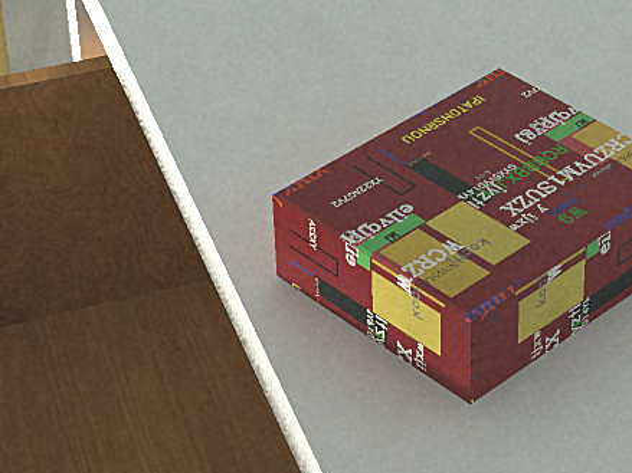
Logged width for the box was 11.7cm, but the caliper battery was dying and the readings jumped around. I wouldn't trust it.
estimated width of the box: 9cm
